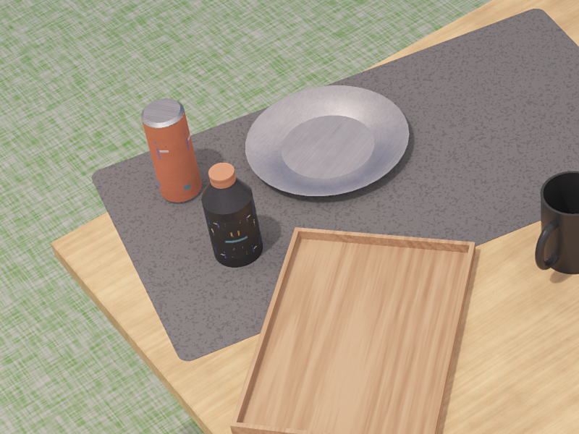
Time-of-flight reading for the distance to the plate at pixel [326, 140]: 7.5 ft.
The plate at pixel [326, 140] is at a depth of 7.5 ft.
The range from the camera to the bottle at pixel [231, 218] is 6.7 ft.
